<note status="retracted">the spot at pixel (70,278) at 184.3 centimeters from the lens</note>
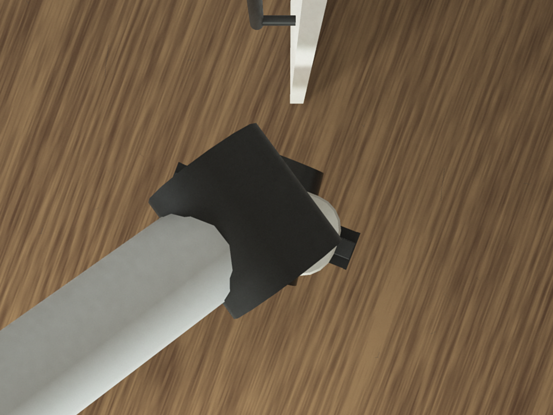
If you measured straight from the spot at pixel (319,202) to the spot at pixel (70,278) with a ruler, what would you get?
The vector from the spot at pixel (319,202) to the spot at pixel (70,278) has a length of 49.2 centimeters.
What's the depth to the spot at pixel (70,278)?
The distance between the lens and the spot at pixel (70,278) is 100.4 centimeters.
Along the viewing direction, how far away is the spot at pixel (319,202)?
The range from the camera to the spot at pixel (319,202) is 58.5 centimeters.
